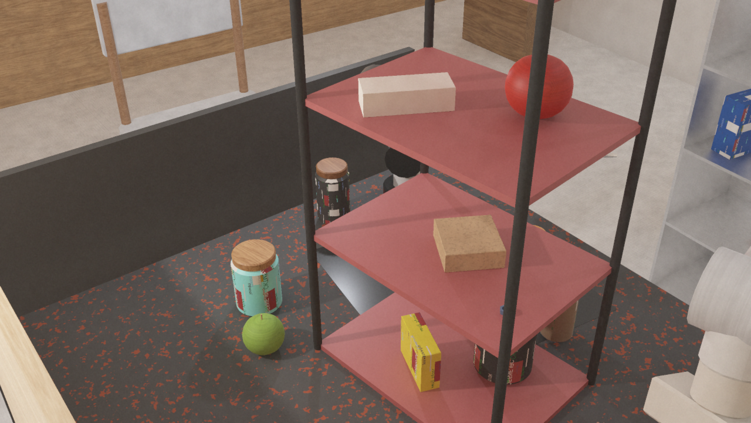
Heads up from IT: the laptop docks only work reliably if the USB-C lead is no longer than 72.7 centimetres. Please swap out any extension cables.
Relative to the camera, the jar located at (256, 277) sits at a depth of 125.5 centimetres.
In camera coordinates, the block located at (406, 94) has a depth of 94.5 centimetres.
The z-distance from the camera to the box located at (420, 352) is 112 centimetres.
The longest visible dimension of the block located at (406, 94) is 12 centimetres.
